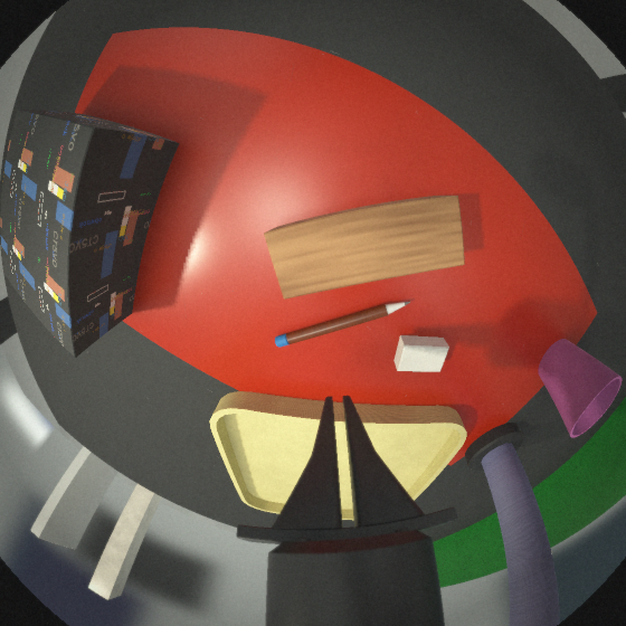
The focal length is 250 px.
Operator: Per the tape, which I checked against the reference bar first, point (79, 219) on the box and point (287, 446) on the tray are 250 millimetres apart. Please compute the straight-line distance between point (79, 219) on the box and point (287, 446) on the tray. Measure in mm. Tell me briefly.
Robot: You said it's 250 millimetres.
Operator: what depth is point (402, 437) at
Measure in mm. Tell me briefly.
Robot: The depth is 206 millimetres.
